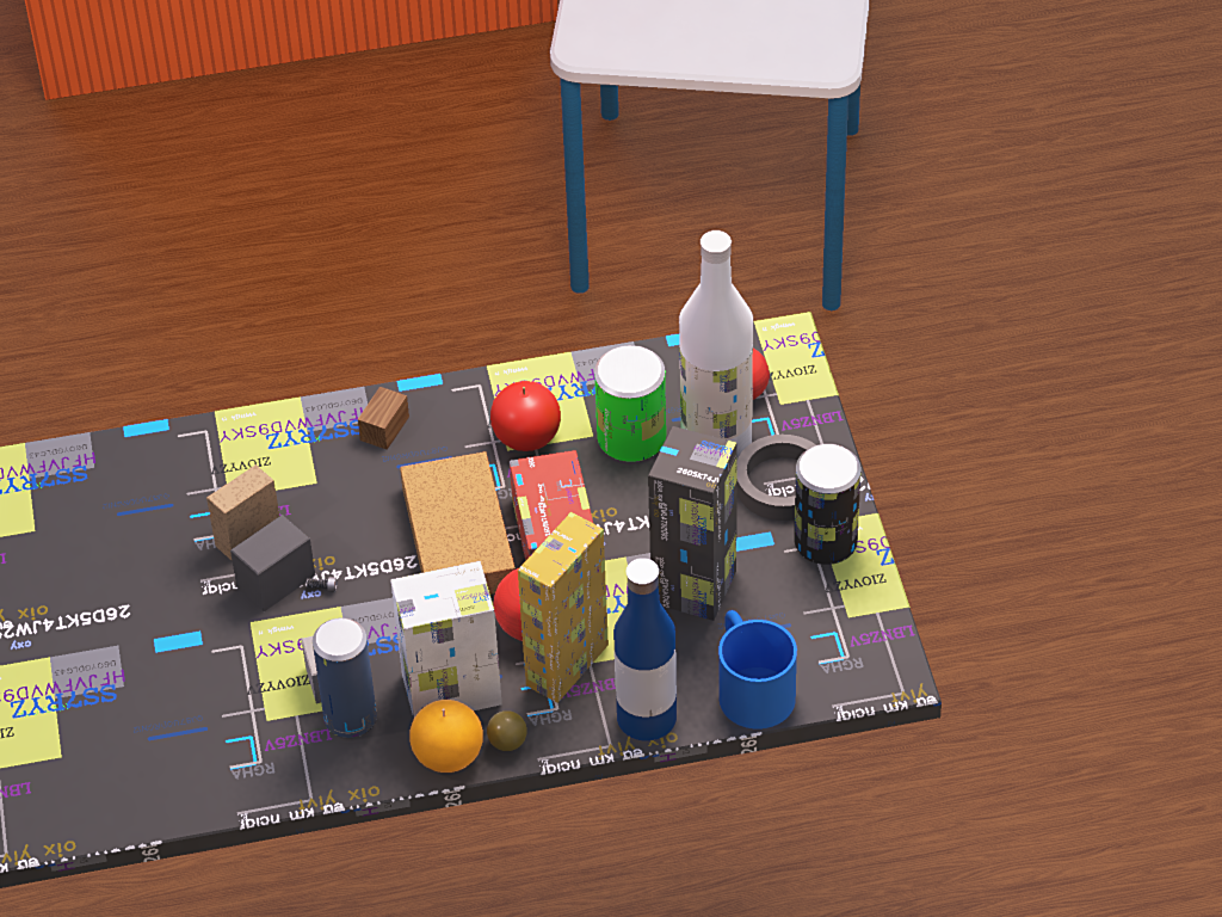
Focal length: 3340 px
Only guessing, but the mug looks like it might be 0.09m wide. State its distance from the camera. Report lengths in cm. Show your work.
Actual size ≈ 7.5 cm
Opposite edges: (719, 669), (795, 671)
Size in the image = √((795 − 719)² + (671 − 669)²) = 76 px
Depth = focal length × actual size ÷ size in the image = 3340 × 7.5 ÷ 76 = 329.6 cm
